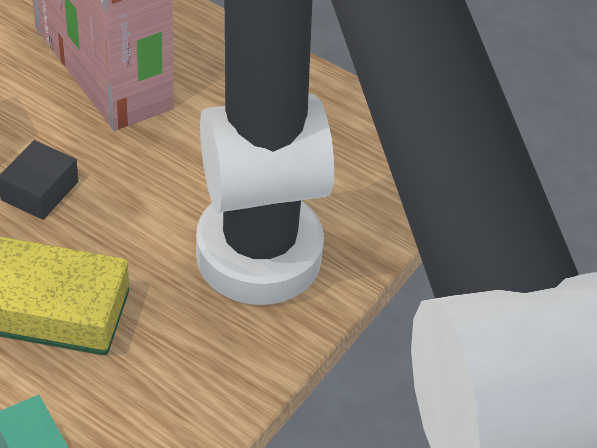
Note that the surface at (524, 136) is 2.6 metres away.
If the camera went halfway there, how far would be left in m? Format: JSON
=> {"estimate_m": 1.3}
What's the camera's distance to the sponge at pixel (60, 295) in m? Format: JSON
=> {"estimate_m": 1.16}
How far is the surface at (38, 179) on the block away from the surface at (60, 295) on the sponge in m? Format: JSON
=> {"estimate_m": 0.16}
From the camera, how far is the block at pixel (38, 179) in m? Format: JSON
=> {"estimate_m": 1.27}
